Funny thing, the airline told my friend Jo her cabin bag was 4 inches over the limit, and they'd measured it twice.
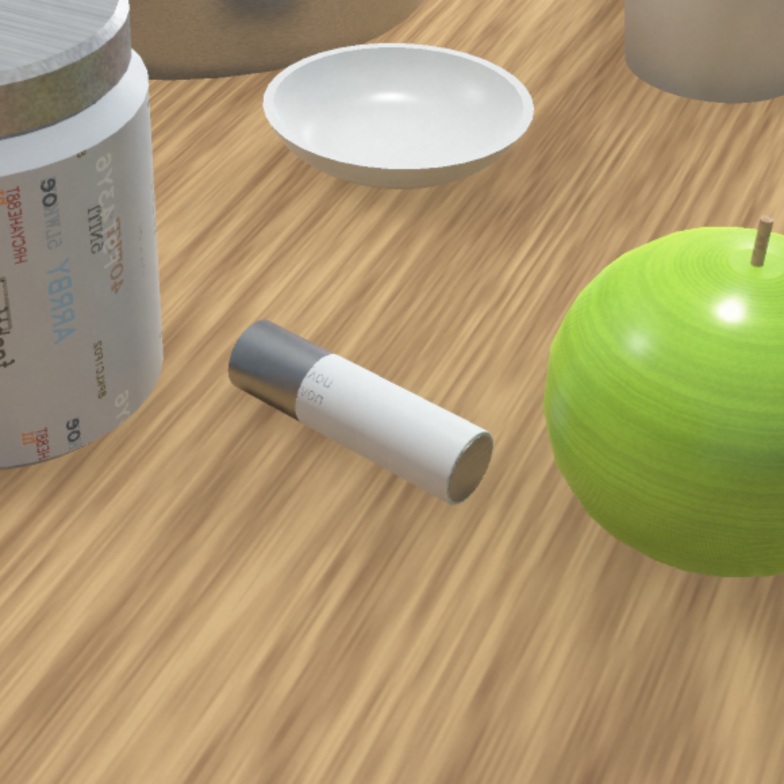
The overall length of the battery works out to 3 inches.
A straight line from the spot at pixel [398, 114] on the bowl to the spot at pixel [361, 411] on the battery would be 7 inches long.
